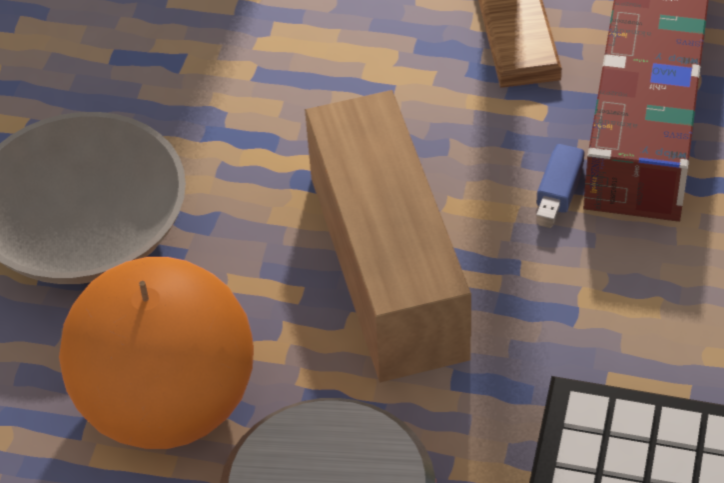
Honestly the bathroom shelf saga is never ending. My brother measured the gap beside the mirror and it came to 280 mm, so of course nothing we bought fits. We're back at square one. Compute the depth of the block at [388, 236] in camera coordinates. around 785 mm
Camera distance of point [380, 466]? around 729 mm
